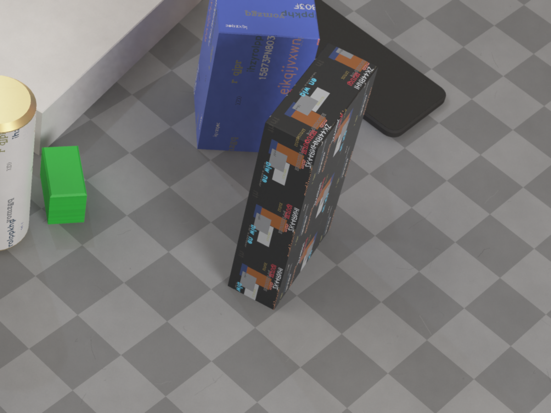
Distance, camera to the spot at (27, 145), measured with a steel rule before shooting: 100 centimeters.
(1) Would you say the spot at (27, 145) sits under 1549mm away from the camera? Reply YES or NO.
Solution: YES
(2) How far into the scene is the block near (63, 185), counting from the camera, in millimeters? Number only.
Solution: 1075
